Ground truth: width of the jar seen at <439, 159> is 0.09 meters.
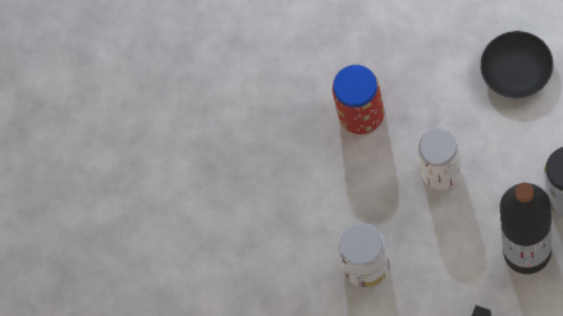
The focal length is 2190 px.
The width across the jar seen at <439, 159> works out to 0.09 meters.
